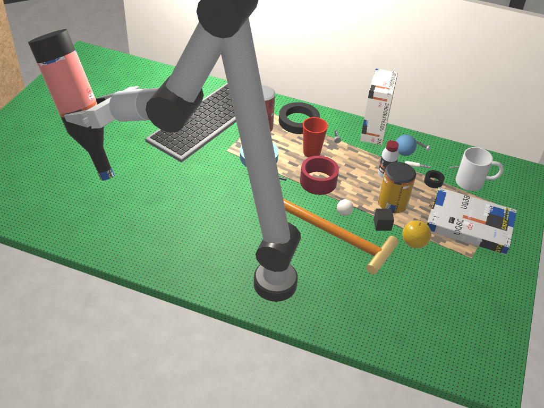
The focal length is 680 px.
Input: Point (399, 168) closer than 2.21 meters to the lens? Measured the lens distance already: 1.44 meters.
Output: yes
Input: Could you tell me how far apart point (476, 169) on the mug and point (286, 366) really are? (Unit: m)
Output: about 0.77 meters
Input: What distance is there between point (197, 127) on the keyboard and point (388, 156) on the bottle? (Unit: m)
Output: about 0.46 meters
